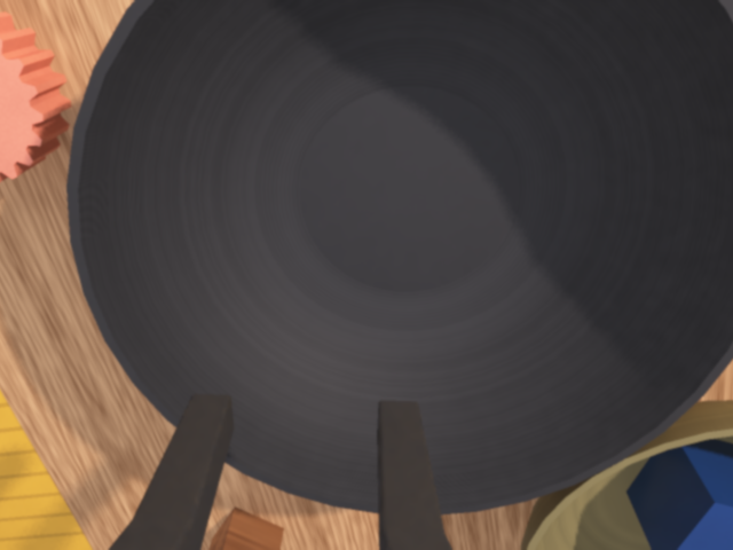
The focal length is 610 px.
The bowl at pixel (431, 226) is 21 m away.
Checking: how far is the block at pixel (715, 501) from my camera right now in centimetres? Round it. 22 cm
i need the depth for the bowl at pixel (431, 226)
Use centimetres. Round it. I think there's been a mix-up: it looks like 21 cm, not 21 m.
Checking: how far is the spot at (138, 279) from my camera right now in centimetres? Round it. 18 cm
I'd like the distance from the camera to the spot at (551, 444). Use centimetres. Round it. 21 cm
